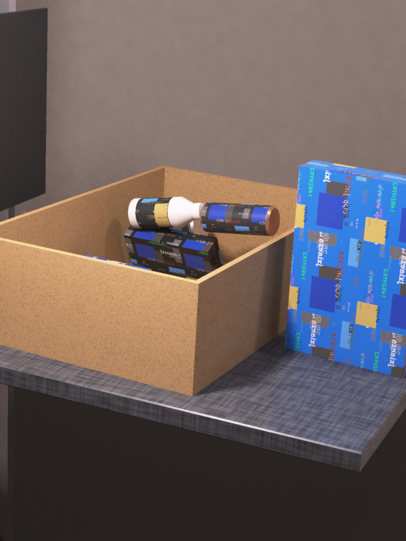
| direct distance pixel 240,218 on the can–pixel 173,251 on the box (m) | 0.16 |
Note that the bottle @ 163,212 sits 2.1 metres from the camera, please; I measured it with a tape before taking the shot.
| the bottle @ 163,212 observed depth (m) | 2.1 |
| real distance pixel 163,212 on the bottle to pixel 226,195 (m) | 0.22 |
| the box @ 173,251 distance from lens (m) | 2.13 |
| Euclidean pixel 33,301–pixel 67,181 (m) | 2.62 |
